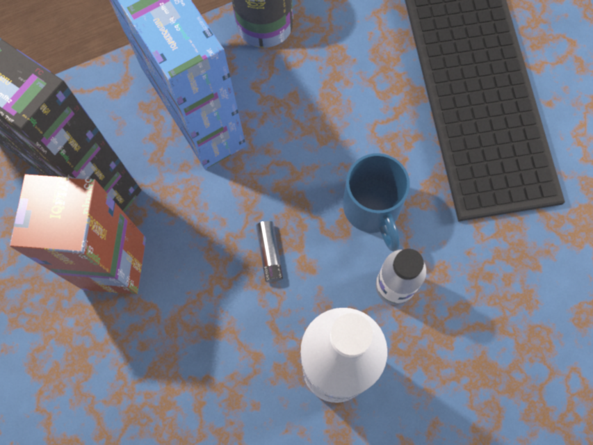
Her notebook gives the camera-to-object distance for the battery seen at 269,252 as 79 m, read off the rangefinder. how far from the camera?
Roughly 79.1 centimetres. The 79 m figure must have the wrong number or unit.
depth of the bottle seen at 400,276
68.9 centimetres
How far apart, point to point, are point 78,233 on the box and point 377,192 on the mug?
37 centimetres
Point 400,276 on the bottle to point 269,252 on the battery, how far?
17.3 centimetres
